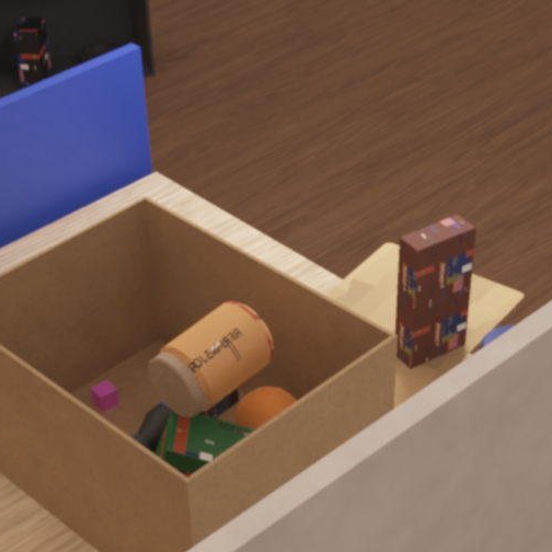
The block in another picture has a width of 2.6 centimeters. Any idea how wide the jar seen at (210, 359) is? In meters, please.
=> 0.08
